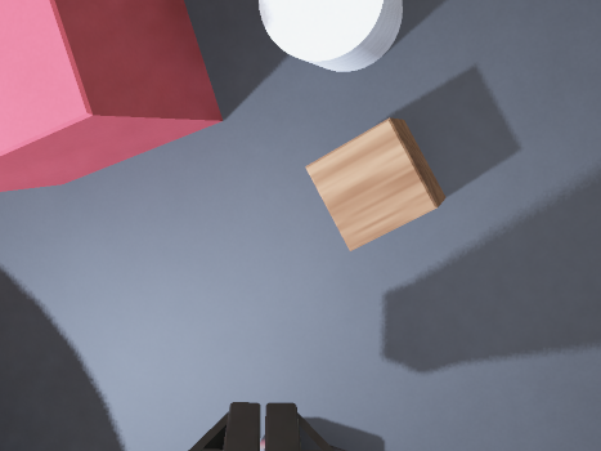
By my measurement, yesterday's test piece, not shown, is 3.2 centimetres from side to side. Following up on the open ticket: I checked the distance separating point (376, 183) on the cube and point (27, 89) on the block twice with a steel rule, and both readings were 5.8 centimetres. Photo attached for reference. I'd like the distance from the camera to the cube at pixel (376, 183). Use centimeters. 10.5 centimetres
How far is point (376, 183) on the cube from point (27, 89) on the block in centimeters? 5.8 centimetres
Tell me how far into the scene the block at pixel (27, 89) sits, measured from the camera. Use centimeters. 9 centimetres
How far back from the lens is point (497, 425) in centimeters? 12.2 centimetres
